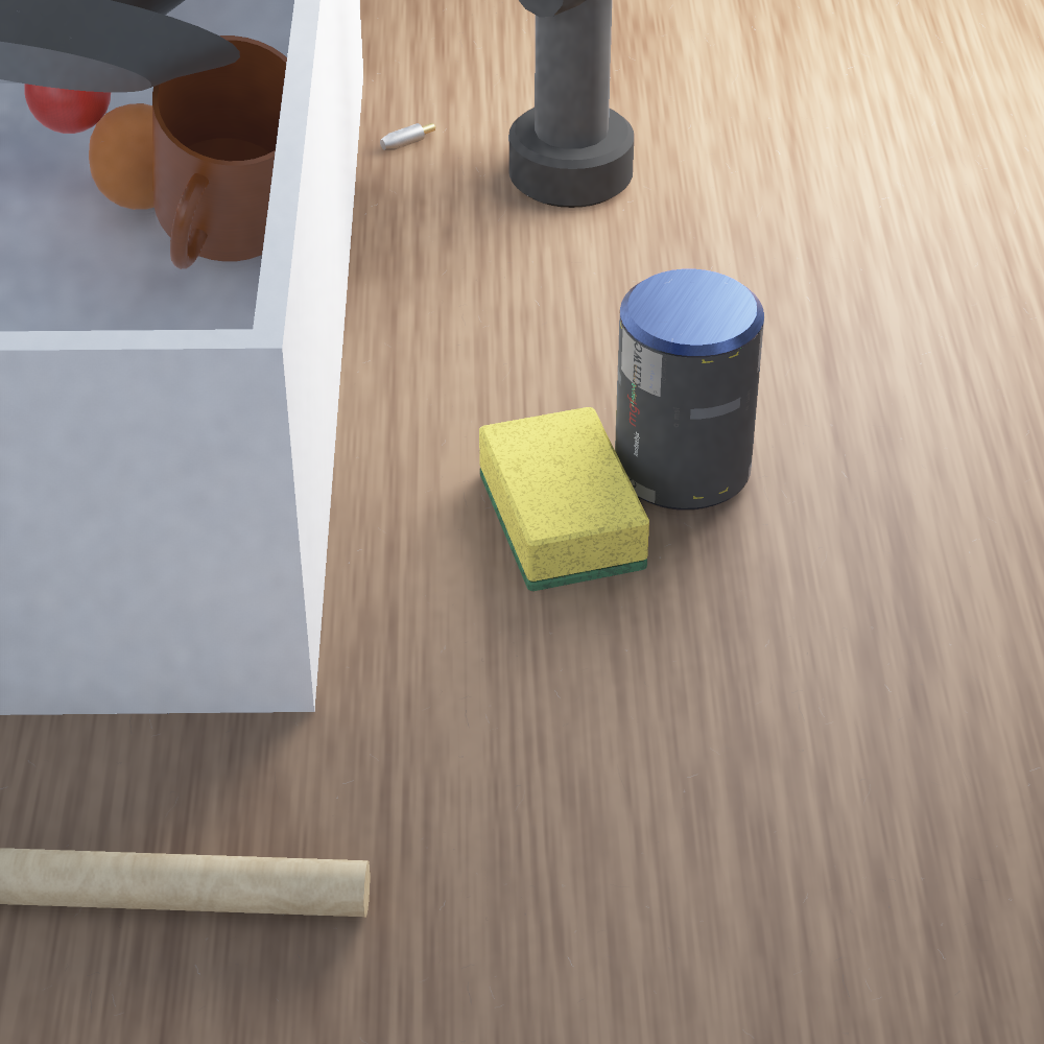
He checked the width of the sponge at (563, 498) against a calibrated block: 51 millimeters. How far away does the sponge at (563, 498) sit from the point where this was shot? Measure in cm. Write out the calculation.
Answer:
Physical size ≈ 5.1 cm, as given
Edges: (501, 523), (624, 472)
Size in pixels = √((624 − 501)² + (523 − 472)²) = 133 px
Focal length ≈ 2260 px
Distance = focal length × physical size ÷ size in pixels = 2260 × 5.1 ÷ 133 = 86.7 cm
